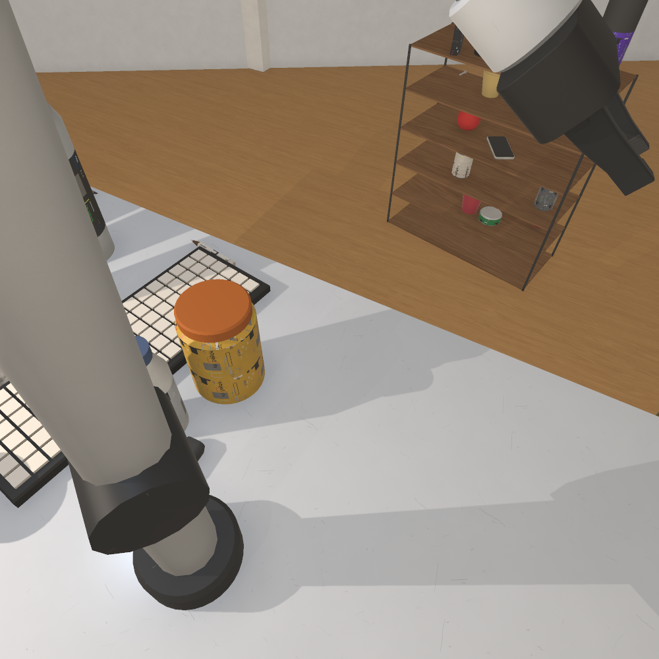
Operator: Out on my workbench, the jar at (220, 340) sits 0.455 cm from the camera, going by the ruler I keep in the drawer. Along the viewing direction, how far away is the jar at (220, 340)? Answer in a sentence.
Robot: About 0.455 m, going by the photo. Is 0.455 cm a typo?
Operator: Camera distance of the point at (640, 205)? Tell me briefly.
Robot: Roughly 2.247 m.
